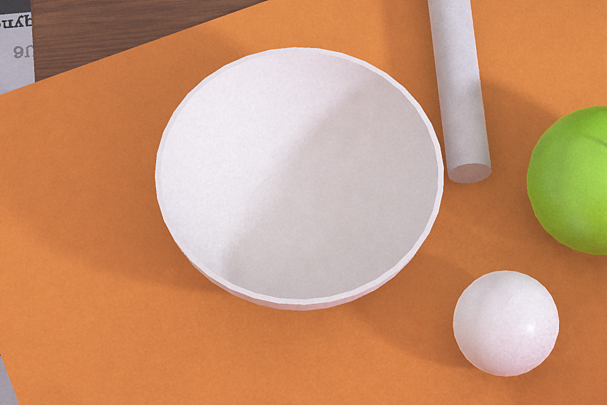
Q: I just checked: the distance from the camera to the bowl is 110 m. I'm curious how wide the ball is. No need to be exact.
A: around 6 cm
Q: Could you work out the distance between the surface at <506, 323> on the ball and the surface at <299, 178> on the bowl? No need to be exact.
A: around 16 cm
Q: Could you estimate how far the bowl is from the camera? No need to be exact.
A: 110 m can't be right. It looks like about 114 cm.
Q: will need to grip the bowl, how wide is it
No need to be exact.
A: around 16 cm
